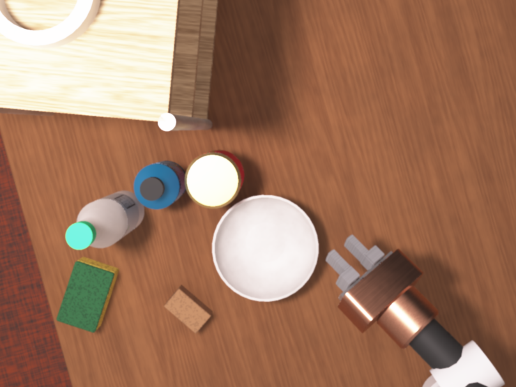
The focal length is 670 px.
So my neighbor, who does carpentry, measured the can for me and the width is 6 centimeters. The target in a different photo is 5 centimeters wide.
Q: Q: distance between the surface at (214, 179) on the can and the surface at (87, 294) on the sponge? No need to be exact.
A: about 22 centimeters
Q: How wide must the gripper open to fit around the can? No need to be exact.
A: 6 centimeters
